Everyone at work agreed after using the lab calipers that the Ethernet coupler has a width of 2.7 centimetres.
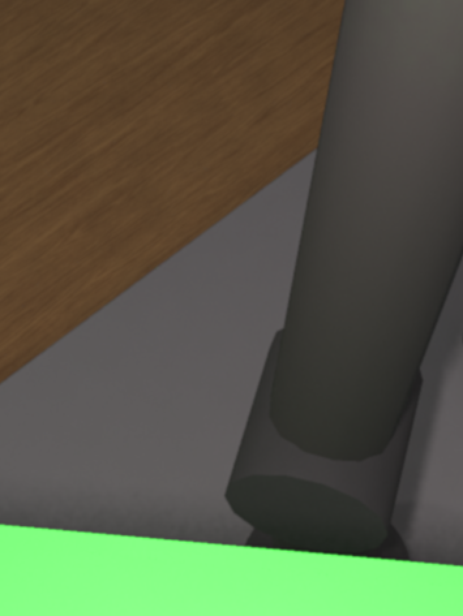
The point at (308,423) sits 46.4 centimetres from the camera.
